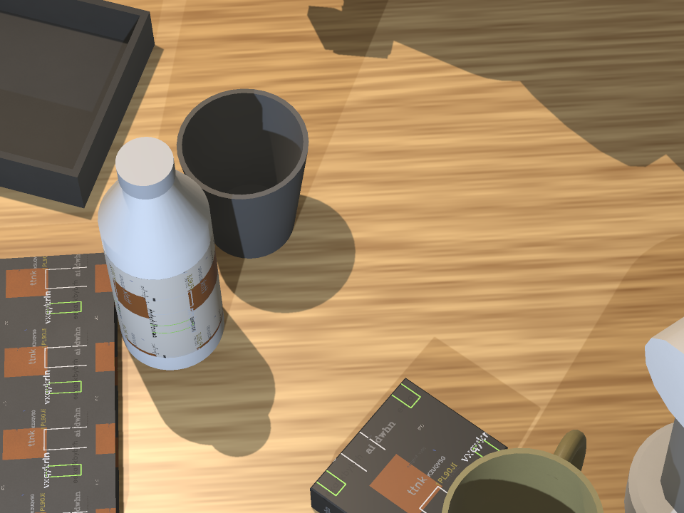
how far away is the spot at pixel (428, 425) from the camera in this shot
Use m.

about 1.26 m

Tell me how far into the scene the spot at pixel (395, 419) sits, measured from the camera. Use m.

about 1.27 m

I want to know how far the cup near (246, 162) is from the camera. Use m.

about 1.36 m

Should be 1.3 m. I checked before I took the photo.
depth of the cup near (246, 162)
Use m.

1.3 m

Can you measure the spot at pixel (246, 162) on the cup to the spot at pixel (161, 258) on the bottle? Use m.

about 0.16 m

